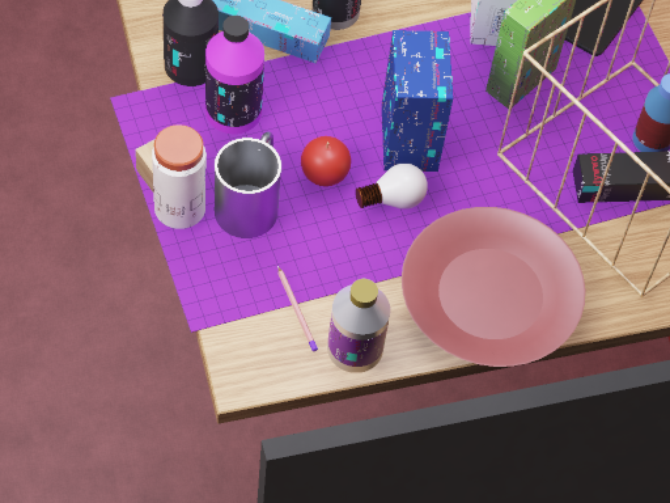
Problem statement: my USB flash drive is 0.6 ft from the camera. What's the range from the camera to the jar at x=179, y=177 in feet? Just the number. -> 6.5
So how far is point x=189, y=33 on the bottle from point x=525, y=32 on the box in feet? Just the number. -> 1.3
